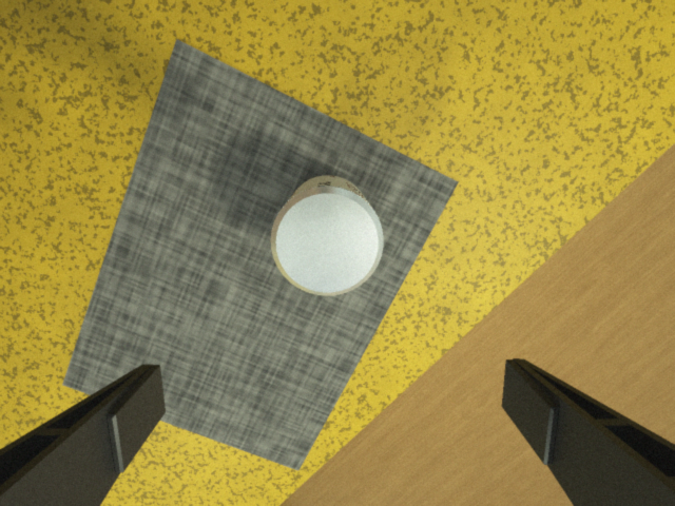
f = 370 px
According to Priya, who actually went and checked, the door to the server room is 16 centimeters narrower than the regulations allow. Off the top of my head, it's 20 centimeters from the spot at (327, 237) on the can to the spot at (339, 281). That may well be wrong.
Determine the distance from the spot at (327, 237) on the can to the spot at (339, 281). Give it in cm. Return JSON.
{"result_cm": 3.1}
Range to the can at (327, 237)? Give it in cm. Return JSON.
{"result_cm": 24}
